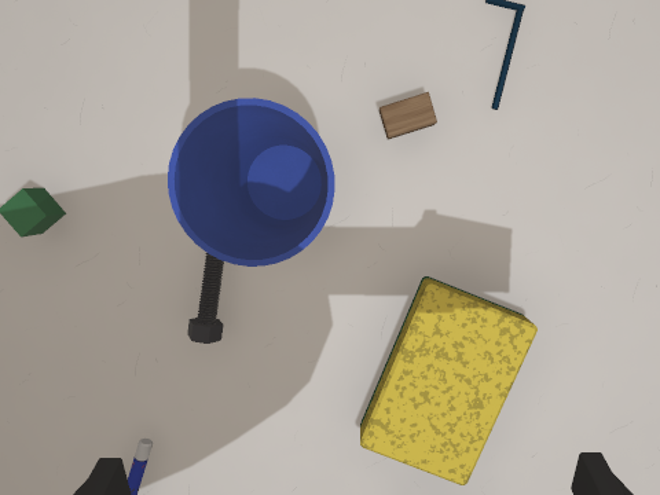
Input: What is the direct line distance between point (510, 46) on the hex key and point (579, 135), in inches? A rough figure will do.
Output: 3in
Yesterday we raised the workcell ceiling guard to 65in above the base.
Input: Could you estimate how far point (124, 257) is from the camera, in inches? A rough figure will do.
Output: 13in
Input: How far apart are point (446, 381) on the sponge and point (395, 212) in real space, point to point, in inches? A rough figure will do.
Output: 4in
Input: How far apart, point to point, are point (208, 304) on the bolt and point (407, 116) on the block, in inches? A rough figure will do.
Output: 6in
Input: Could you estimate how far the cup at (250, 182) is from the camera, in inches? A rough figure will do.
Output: 13in
